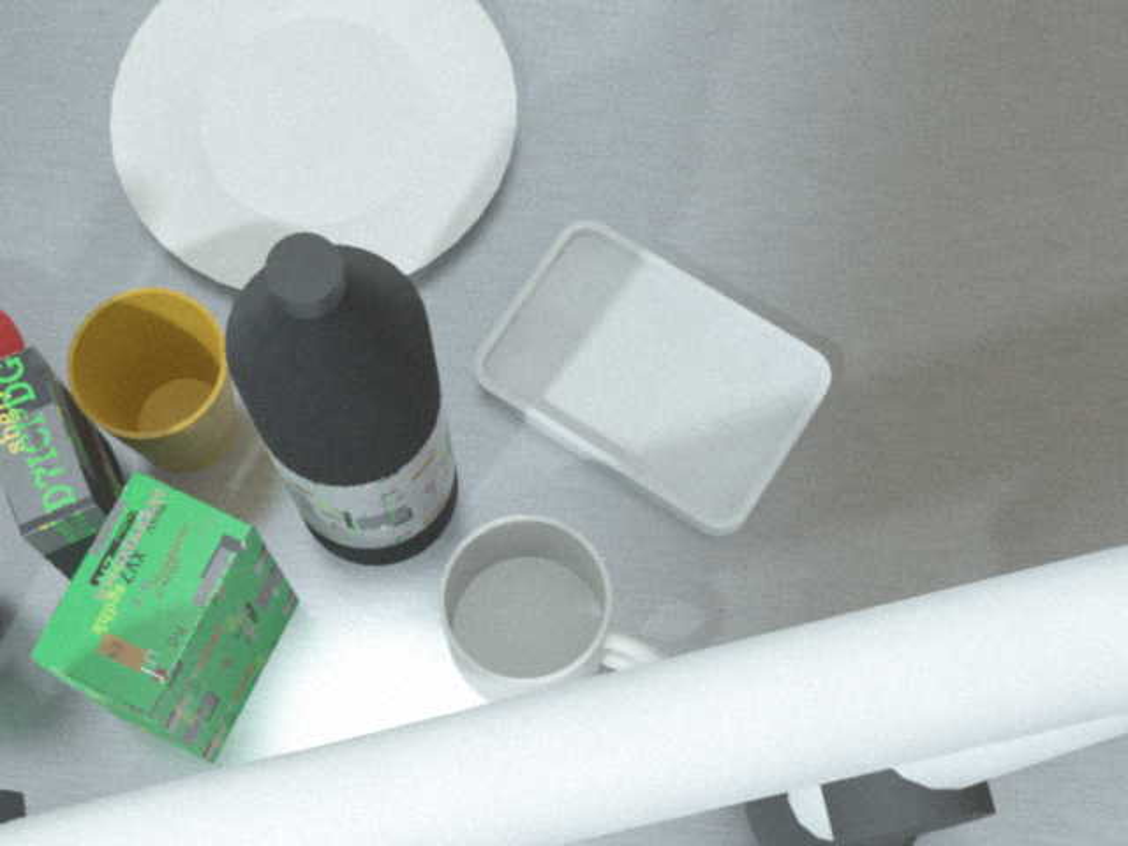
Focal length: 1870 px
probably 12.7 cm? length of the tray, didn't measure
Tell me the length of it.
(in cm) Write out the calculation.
Distance from the camera: about 102.7 cm
Endpoints: (520, 293), (785, 457)
Span in the image = sqrt((785 - 520)^2 + (457 - 293)^2) = 312 px
Physical span = distance from the camera * span in the image / focal length = 102.7 * 312 / 1870 = 17.1 cm
